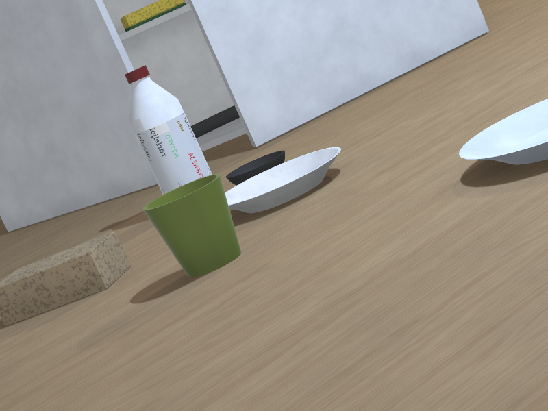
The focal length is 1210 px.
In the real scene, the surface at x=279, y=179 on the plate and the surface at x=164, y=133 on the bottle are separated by 218mm, point to point.
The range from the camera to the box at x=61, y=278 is 1254mm.
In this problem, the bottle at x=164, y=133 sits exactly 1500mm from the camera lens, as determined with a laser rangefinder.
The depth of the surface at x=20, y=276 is 1256mm.
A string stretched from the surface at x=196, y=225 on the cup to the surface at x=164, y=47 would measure 1276mm.
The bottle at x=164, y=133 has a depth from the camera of 1500mm.
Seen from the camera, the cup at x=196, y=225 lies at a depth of 1071mm.
